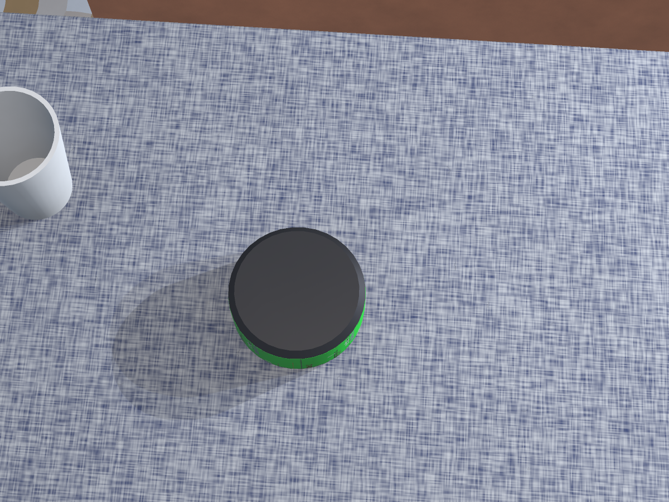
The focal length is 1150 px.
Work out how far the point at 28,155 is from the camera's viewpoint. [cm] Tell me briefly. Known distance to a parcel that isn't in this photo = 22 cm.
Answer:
Maybe 76.7 cm.
